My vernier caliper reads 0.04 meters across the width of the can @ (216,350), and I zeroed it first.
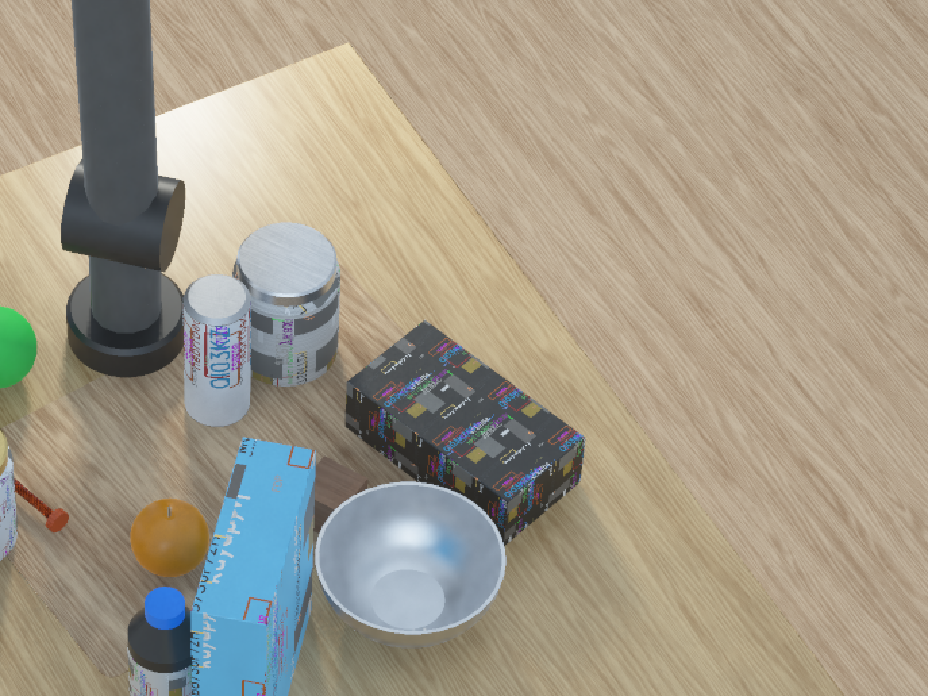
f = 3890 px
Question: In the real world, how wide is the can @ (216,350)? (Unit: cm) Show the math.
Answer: Actual span = 4.0 cm, as given
There's nothing to calculate: the width is 4.0 cm.
